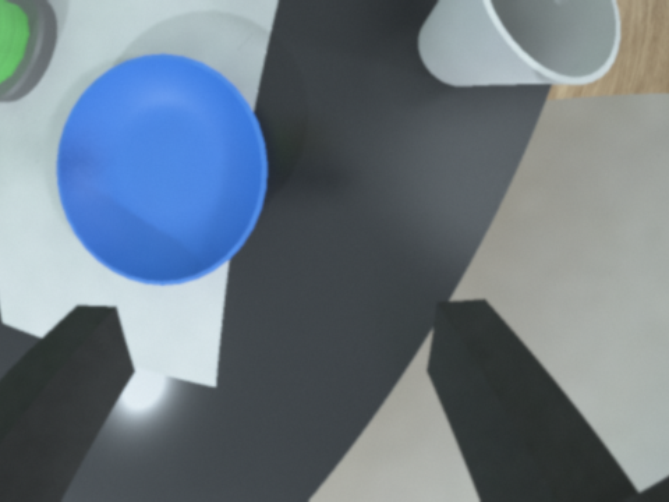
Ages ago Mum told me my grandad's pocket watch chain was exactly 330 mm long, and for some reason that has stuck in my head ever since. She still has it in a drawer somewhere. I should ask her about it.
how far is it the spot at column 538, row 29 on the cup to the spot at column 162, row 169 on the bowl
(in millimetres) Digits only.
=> 245
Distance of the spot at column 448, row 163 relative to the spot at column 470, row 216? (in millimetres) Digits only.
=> 41
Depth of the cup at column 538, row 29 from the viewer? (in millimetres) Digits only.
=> 159
